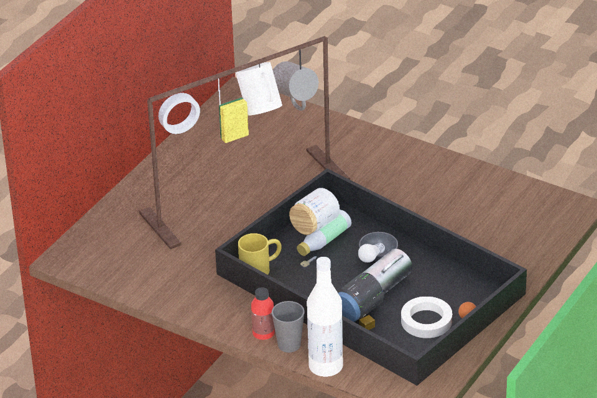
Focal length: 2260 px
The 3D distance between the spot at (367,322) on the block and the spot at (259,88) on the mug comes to 0.63 metres.
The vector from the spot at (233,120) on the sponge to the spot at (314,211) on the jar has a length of 0.29 metres.
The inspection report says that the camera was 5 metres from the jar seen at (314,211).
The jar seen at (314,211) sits 5 metres from the camera.
